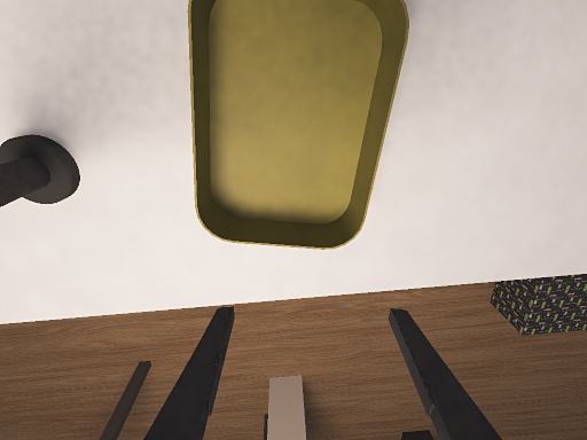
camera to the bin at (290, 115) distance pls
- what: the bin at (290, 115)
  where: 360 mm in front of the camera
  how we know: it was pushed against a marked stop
360 mm
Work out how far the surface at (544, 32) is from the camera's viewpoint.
336 mm
